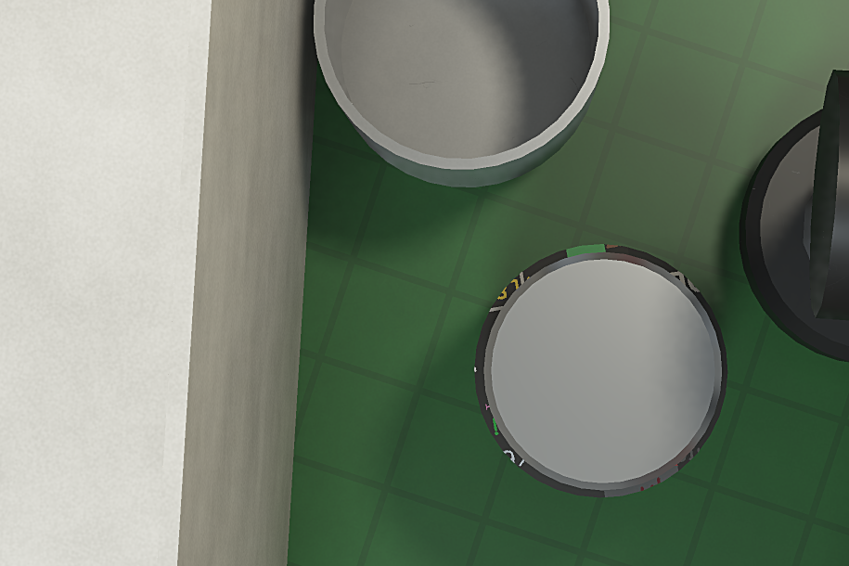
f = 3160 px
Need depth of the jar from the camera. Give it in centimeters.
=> It's about 85.1 centimeters away.
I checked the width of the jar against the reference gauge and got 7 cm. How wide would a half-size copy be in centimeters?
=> That would be 3.5 centimeters.
